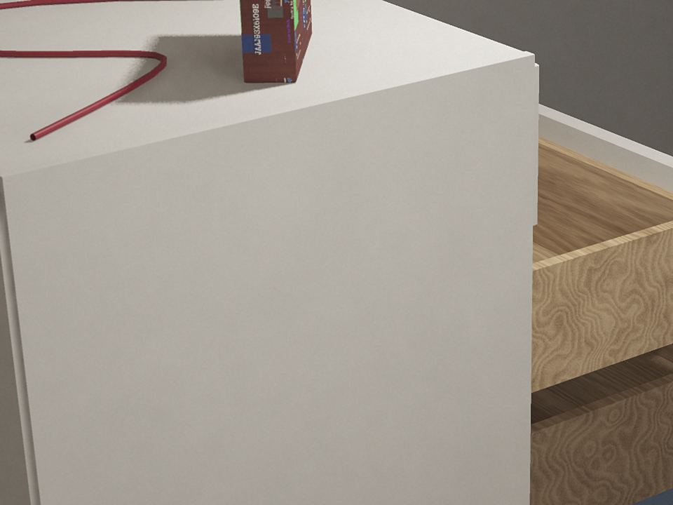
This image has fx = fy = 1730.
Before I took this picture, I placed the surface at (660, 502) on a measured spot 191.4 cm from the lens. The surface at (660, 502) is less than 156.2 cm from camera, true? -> No.
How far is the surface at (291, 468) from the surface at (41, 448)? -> 18.9 cm.
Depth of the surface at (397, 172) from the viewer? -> 113.2 cm.
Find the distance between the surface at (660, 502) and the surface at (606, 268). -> 69.5 cm.
